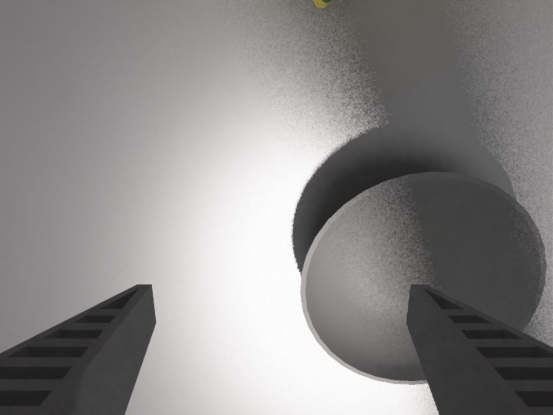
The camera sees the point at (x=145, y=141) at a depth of 0.249 meters.
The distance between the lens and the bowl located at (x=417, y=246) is 0.266 meters.
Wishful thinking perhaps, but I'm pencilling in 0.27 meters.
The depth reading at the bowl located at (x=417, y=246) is 0.266 meters.
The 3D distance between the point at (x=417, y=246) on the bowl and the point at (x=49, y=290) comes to 0.243 meters.
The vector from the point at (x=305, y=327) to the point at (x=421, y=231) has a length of 0.102 meters.
